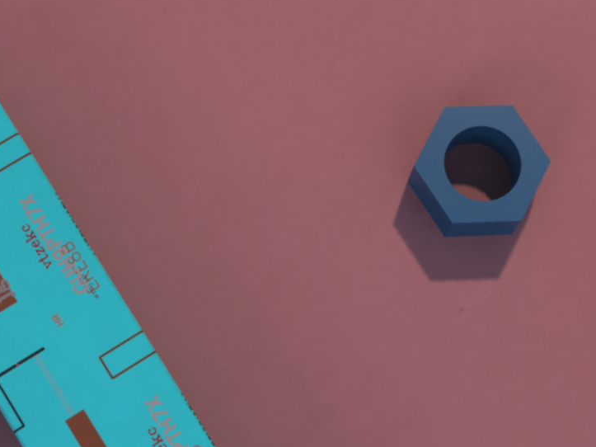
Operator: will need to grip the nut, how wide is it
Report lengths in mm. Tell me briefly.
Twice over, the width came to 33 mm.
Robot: The nut measures 33 mm across.
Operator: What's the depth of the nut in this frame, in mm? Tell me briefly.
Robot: The range from the camera to the nut is 480 mm.
